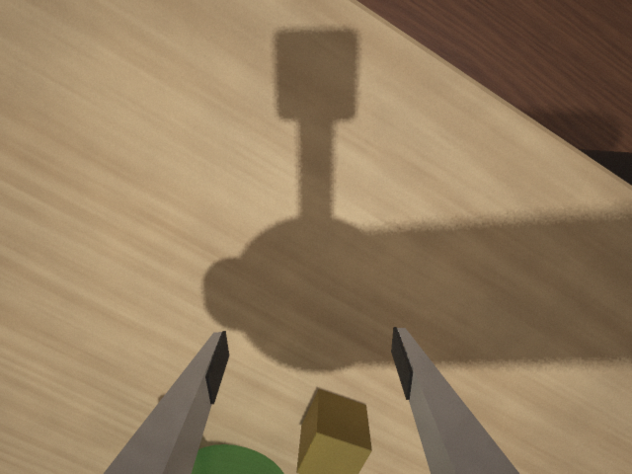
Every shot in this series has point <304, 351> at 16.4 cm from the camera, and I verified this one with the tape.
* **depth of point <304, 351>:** 16.4 cm
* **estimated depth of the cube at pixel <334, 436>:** 14.6 cm
